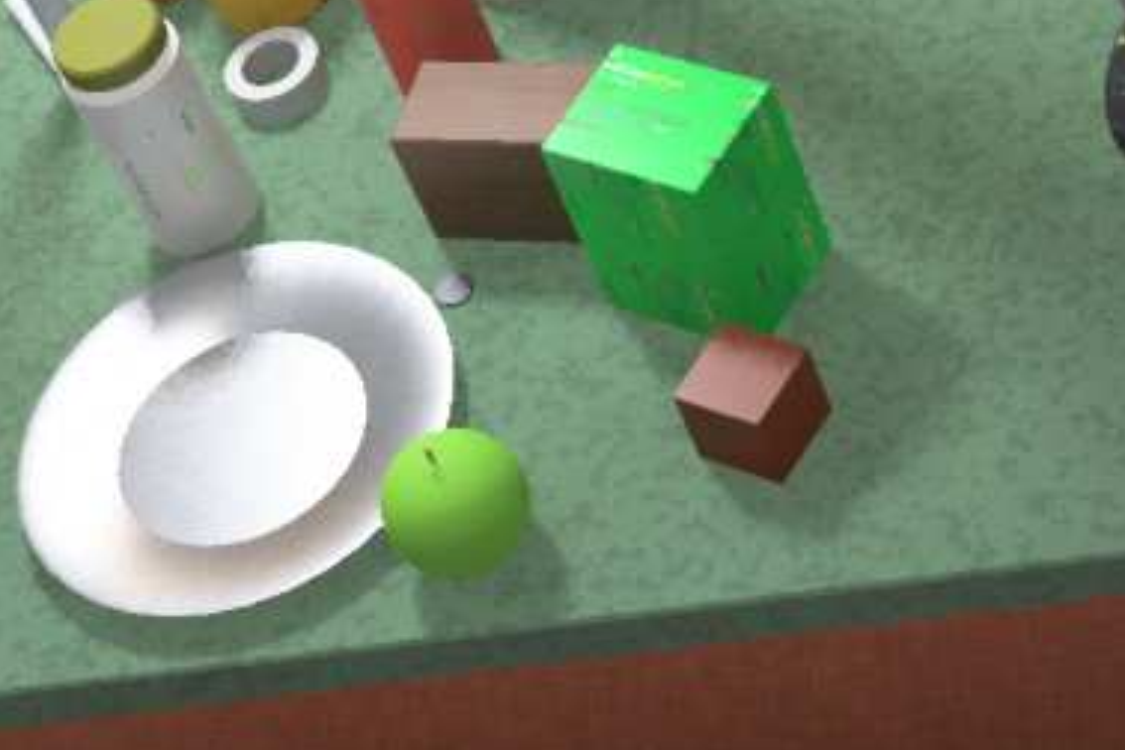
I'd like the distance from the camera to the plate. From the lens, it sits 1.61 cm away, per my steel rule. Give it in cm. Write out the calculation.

1.61 cm can't be right, so I'll go by the picture.
Actual size: about 21.6 cm
Edges: (39, 559), (426, 301)
Size in pixels = sqrt((426 - 39)^2 + (559 - 301)^2) = 465 px
Focal length: about 3470 px
Depth = focal length * actual size / size in pixels = 3470 * 21.6 / 465 = 161.2 cm
